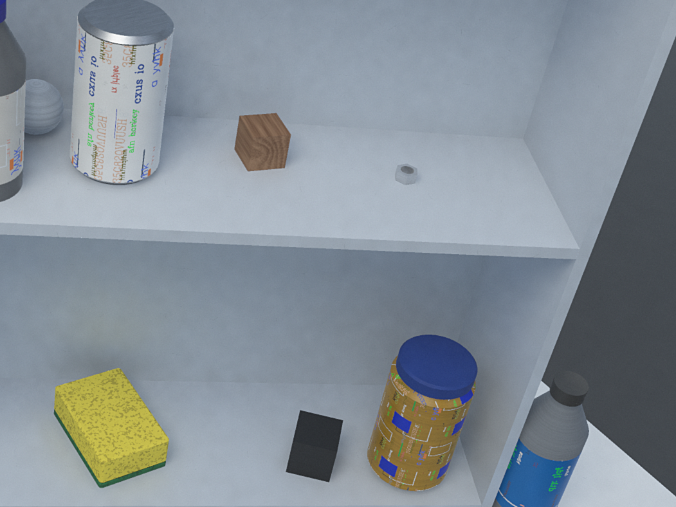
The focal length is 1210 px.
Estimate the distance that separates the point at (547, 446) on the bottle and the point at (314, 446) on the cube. about 0.201m
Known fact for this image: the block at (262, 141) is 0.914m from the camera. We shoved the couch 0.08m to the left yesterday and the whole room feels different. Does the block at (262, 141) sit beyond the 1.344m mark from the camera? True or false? false
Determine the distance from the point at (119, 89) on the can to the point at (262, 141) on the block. about 0.129m
